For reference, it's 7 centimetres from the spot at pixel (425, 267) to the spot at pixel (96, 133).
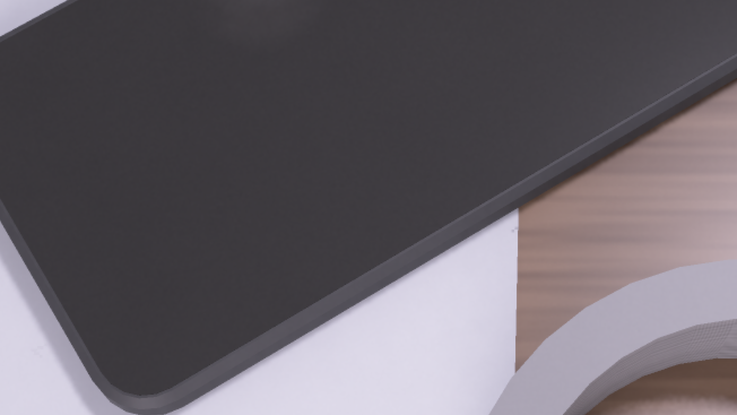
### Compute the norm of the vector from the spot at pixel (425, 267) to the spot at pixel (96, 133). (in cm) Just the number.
7

